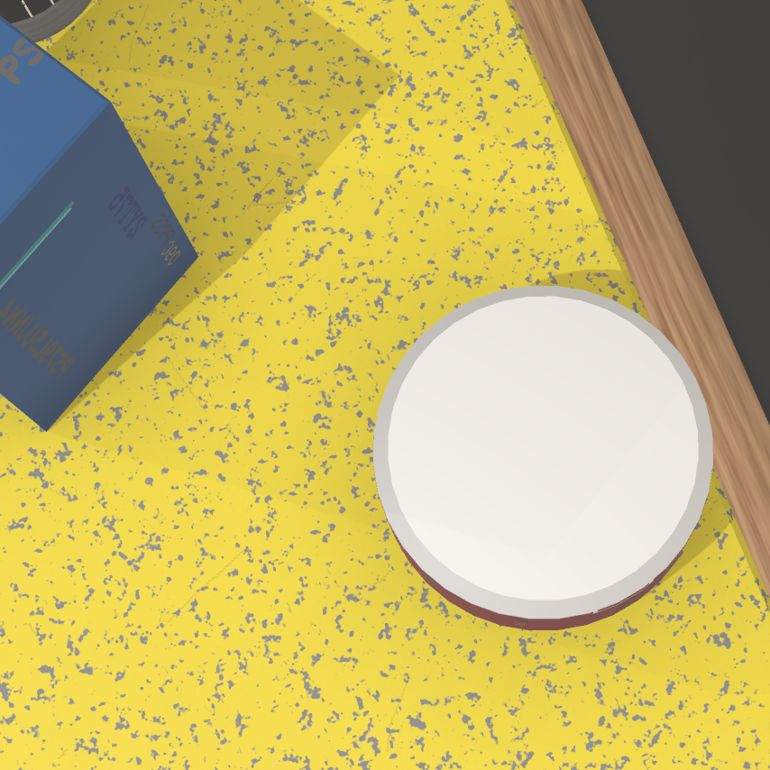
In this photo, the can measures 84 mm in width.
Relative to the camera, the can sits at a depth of 464 mm.
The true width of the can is 84 mm.
